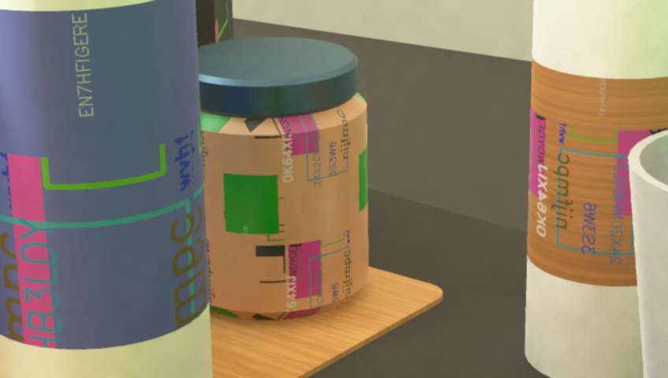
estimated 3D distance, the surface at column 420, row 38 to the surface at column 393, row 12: 99 mm
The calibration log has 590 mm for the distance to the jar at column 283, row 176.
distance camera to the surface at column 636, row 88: 521 mm
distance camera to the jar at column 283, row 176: 590 mm
